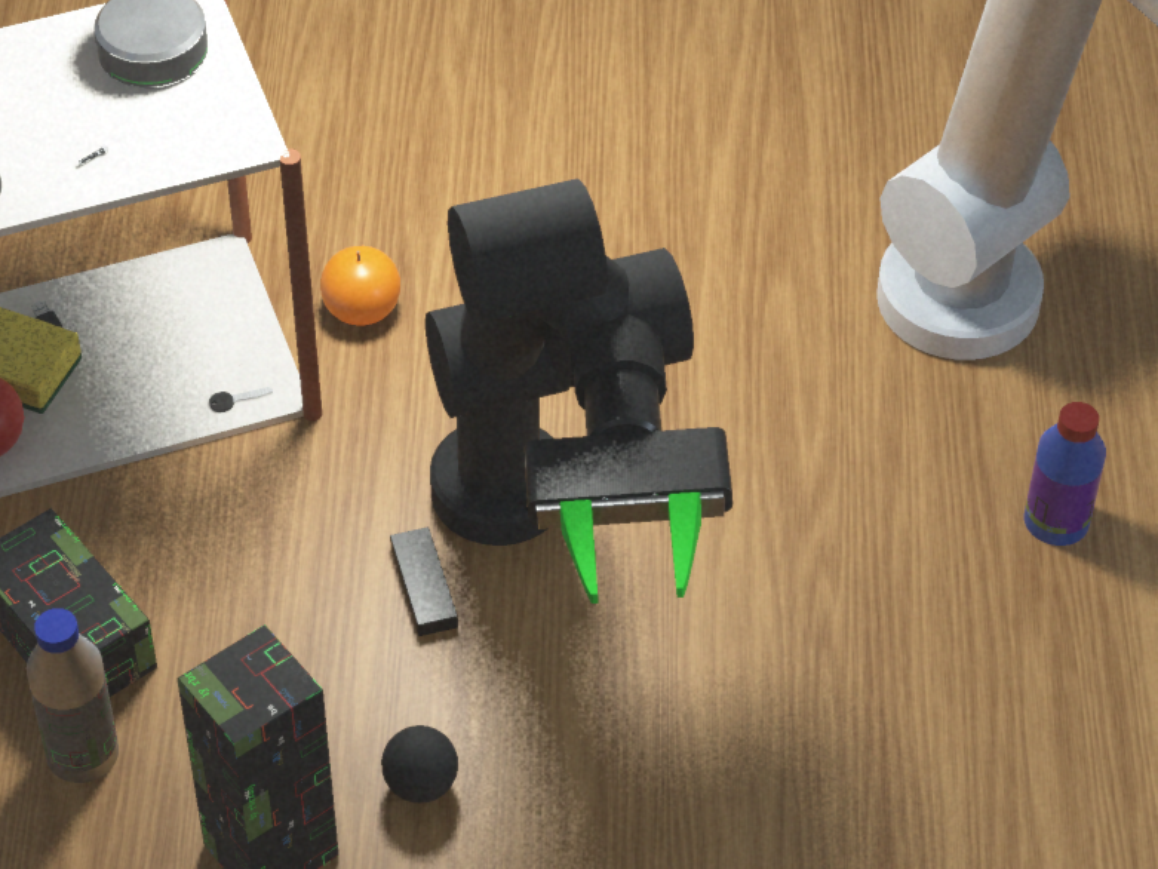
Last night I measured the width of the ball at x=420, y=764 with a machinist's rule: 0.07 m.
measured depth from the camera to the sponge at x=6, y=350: 3.07 m
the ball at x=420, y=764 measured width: 0.07 m
